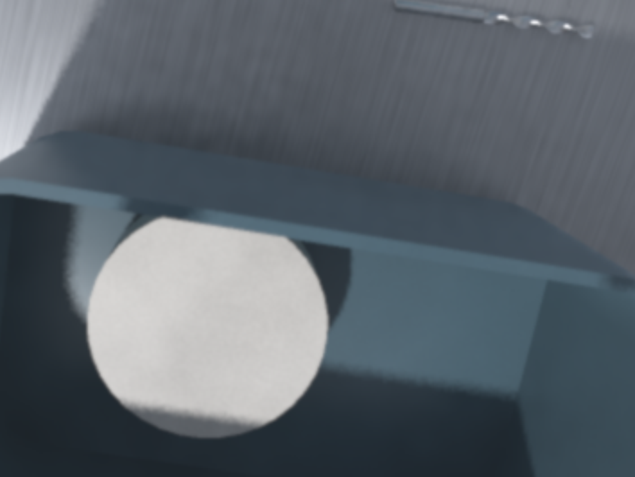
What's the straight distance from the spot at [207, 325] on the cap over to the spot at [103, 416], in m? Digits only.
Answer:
0.049
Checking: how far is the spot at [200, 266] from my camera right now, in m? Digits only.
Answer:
0.222
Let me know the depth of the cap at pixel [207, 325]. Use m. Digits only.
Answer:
0.226
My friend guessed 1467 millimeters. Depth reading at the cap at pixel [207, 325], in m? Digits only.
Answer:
0.226
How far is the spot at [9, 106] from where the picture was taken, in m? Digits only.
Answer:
0.234
